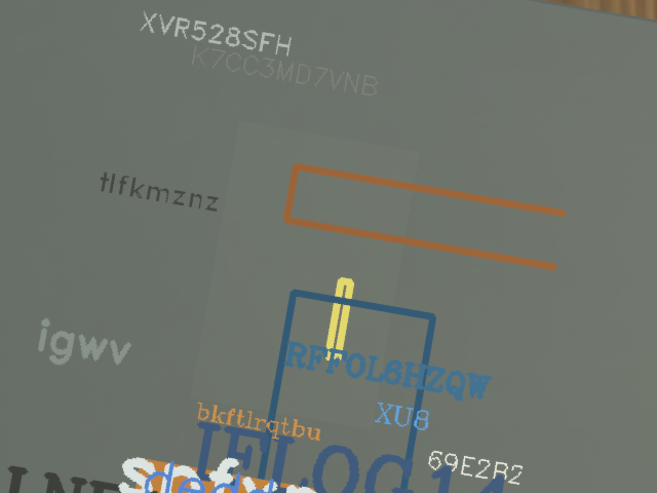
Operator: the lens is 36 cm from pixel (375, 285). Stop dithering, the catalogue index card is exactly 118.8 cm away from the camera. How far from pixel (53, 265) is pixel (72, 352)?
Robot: 2.5 cm.
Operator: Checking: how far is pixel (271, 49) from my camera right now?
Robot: 36.3 cm.
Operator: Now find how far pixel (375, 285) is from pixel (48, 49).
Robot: 11.6 cm.
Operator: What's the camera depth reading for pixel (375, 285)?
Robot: 36 cm.
